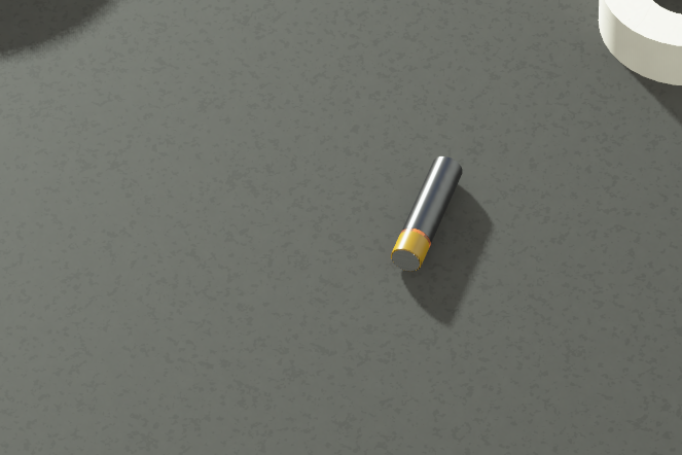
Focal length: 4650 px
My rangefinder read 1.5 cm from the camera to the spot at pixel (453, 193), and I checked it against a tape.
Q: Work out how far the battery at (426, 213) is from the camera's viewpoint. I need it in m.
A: 1.5 m.
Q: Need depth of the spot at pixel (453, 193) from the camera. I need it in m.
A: That 1.5 cm doesn't fit this picture. I'd estimate 1.5 m.
